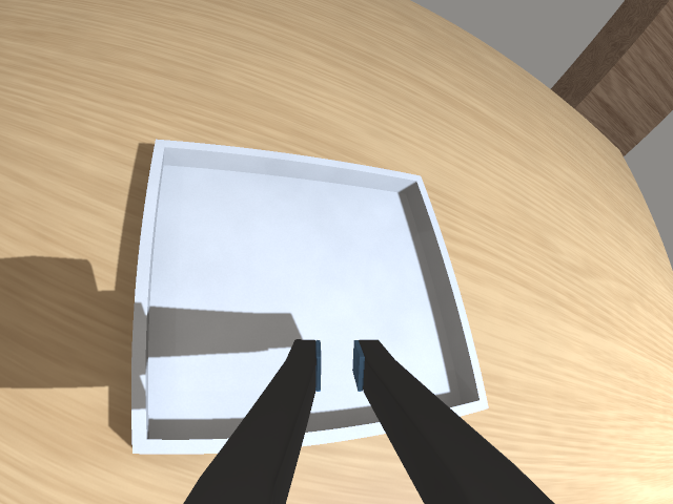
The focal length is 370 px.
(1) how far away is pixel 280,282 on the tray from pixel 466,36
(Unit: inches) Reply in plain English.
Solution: I get 24 inches.
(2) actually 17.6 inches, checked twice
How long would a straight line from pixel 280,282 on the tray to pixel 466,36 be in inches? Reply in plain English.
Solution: Straight line: 17.6 inches.
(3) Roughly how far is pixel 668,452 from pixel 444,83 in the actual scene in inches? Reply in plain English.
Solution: I get 14.4 inches.
